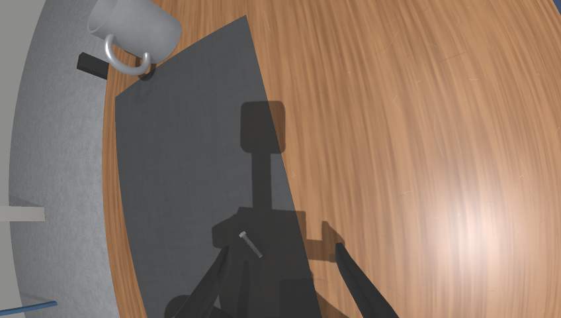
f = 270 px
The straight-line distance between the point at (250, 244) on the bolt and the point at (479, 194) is 19.8 cm.
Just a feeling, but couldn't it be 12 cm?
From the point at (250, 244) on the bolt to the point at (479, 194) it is 19.8 cm.
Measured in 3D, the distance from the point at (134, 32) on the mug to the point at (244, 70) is 13.6 cm.
